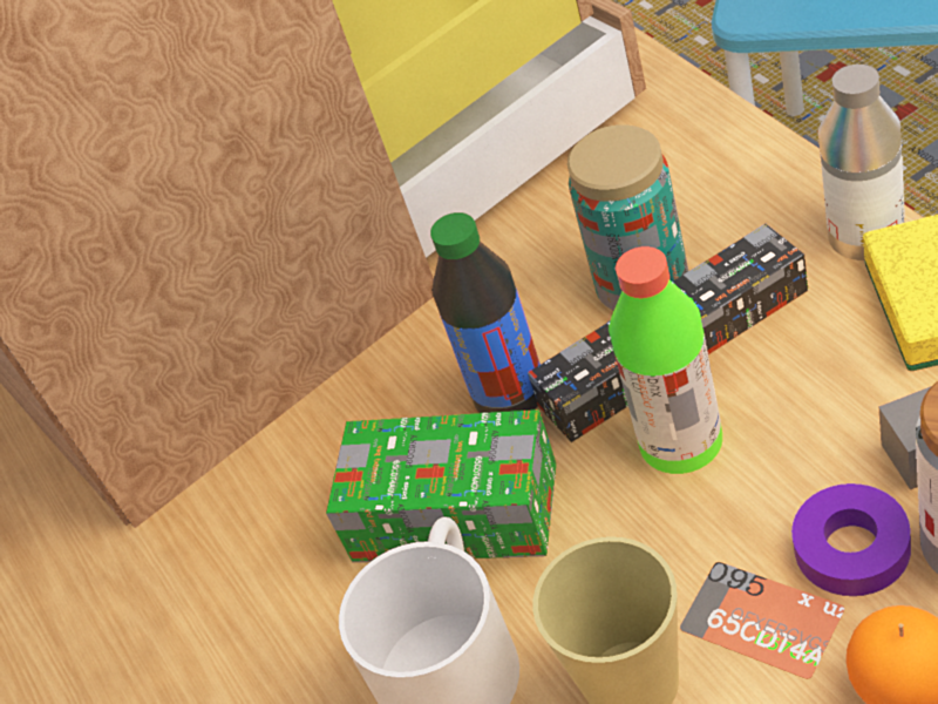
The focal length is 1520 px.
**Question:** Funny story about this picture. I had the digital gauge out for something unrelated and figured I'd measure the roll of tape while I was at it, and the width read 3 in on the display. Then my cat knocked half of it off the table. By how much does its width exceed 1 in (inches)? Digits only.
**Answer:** 2

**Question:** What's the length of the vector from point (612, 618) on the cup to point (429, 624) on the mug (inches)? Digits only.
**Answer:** 6

